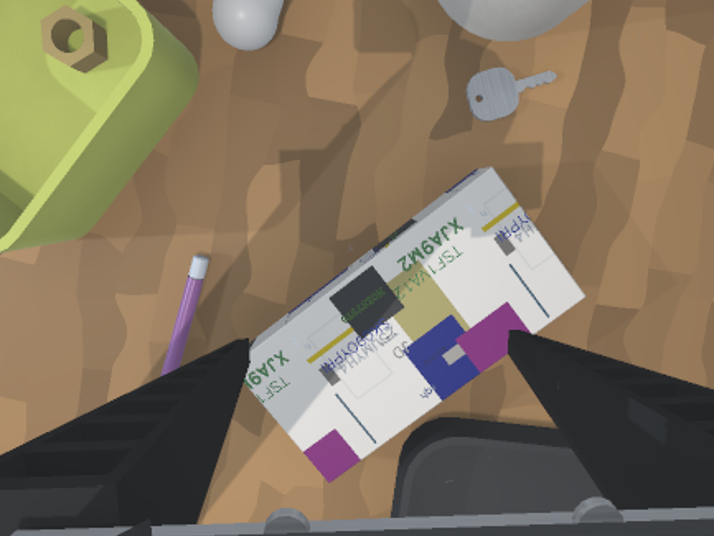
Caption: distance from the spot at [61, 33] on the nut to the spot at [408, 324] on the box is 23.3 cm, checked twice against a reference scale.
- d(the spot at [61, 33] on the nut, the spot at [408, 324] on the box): 23.3 cm.
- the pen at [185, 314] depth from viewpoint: 24 cm.
